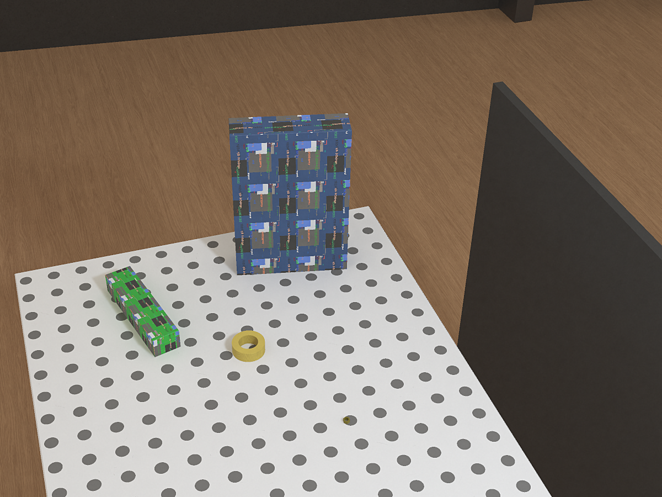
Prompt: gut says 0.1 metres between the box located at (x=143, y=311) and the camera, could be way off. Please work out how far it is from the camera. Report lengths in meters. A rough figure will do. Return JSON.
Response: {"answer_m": 1.6}

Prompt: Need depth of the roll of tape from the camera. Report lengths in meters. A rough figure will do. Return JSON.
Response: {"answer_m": 1.6}

